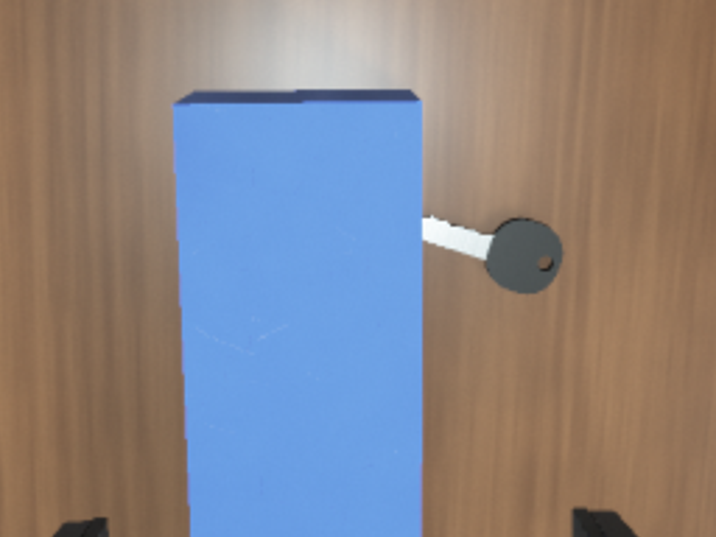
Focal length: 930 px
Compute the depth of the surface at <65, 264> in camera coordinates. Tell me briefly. Roughly 0.234 m.
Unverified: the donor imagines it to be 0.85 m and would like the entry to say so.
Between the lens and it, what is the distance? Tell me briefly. Roughly 0.234 m.
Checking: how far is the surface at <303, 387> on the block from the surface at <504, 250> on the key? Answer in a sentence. I get 0.062 m.
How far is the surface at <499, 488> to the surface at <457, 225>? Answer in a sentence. It comes to 0.073 m.
